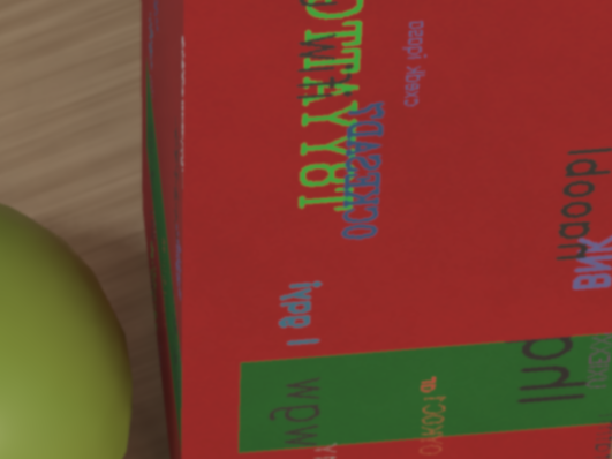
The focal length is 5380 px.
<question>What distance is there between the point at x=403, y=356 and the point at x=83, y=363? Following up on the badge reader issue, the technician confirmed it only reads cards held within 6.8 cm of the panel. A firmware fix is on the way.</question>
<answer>4.7 cm</answer>
